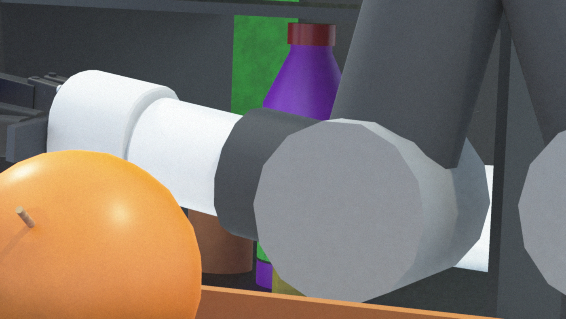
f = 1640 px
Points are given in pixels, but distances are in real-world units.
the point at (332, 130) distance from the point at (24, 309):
25.5cm.
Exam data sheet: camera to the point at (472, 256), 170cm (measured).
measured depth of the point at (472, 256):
170cm.
